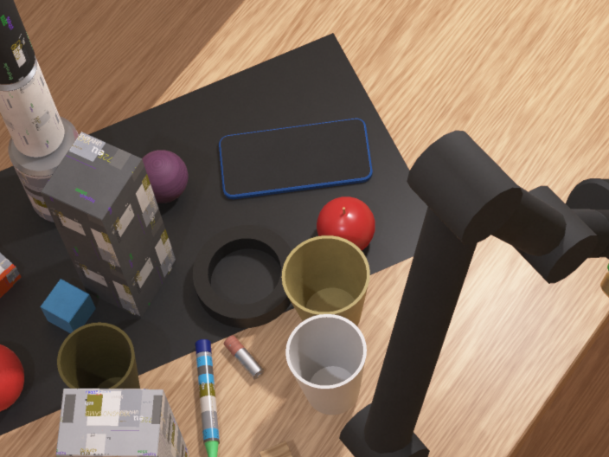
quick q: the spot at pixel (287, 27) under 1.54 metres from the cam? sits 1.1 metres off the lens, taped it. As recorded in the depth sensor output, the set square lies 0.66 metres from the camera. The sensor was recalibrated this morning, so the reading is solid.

Yep

